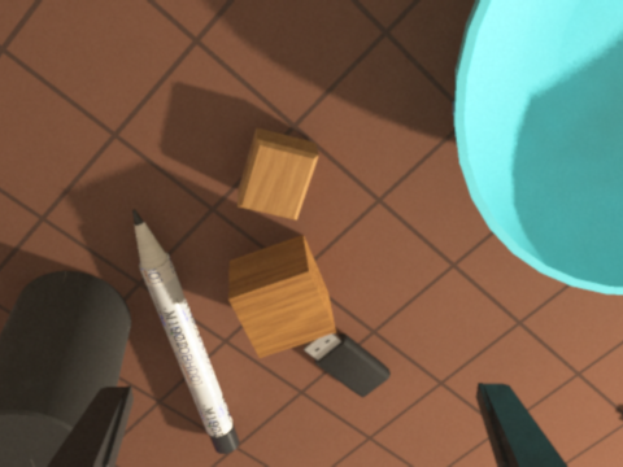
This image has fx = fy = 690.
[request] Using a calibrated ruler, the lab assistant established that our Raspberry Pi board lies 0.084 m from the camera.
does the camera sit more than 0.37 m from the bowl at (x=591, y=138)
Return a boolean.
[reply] False
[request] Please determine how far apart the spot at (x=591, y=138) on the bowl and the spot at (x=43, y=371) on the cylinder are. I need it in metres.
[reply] 0.21
